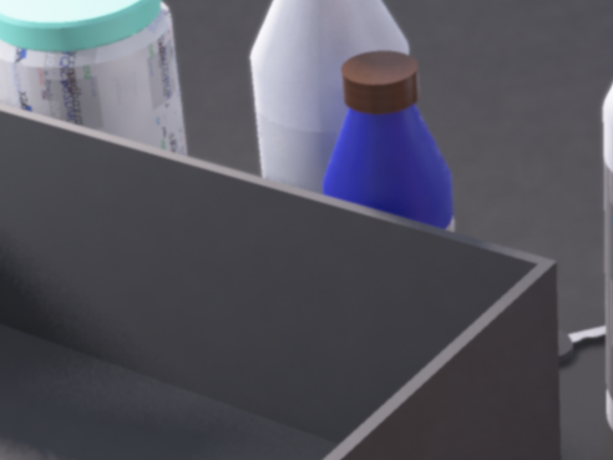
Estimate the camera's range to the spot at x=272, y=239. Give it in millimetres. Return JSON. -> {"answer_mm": 868}
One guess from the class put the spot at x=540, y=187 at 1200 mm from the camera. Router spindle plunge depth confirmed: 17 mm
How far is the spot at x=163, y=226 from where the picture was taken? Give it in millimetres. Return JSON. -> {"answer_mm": 904}
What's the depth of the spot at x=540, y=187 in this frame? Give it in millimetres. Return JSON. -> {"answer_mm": 2737}
